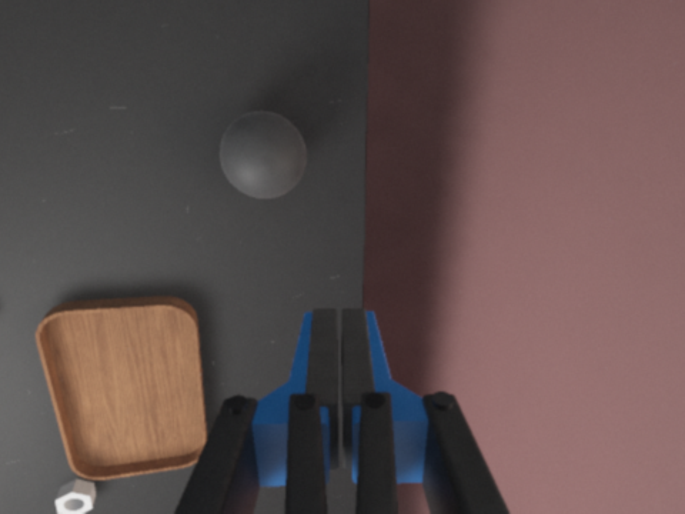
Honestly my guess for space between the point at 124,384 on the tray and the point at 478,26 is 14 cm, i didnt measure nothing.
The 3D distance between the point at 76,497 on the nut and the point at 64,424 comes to 9.8 cm.
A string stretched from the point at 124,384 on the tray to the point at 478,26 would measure 54 cm.
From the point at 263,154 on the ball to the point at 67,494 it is 42.4 cm.
